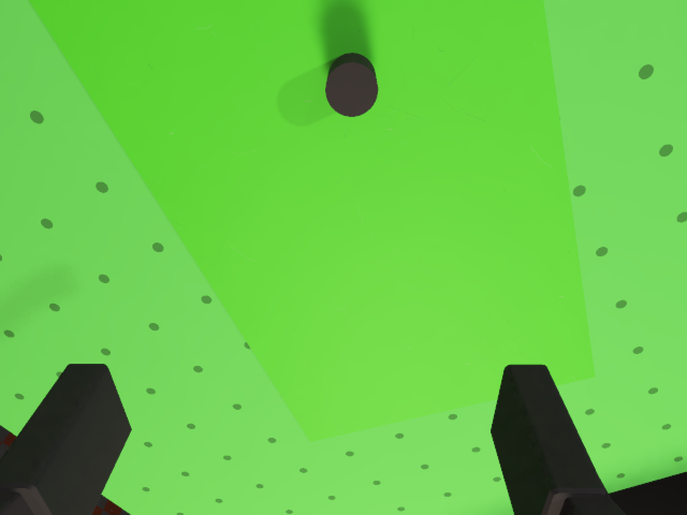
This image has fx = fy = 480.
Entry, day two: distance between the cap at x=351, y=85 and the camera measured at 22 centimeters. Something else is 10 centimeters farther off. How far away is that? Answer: 32 centimeters.
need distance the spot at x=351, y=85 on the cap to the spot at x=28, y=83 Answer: Approx. 17 centimeters.
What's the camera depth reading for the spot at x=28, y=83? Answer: Approx. 24.8 centimeters.
